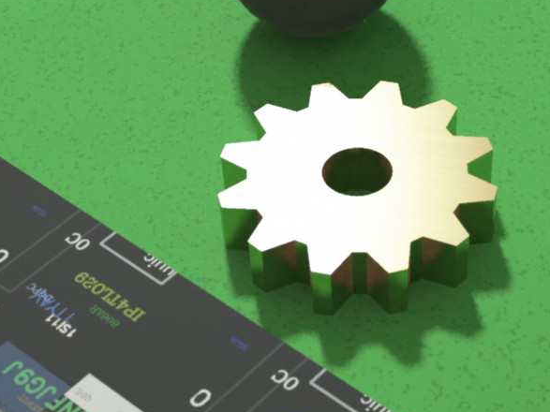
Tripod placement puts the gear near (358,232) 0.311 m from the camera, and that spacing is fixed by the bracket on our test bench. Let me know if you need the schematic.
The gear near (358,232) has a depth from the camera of 0.311 m.
